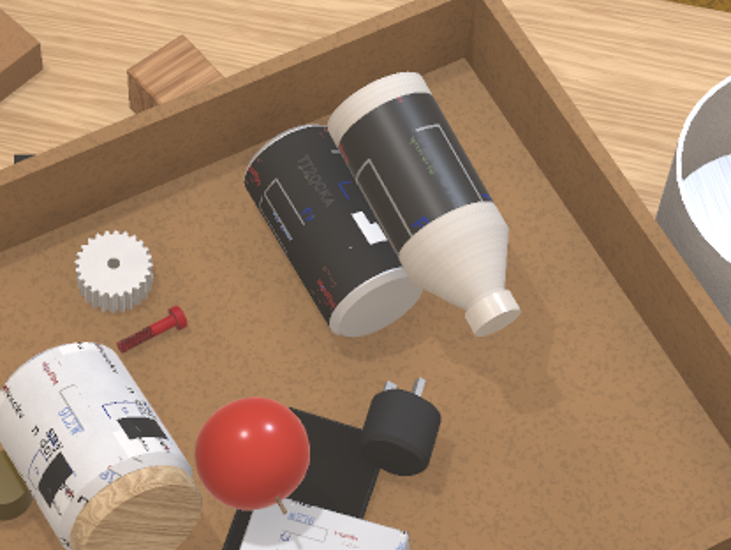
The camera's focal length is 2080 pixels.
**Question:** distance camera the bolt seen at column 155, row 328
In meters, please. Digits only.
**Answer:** 1.265

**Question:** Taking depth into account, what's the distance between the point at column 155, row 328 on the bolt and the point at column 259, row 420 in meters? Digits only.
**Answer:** 0.158

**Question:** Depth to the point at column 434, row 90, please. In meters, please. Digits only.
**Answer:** 1.38

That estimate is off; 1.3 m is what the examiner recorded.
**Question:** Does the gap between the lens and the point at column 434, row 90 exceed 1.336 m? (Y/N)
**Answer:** N

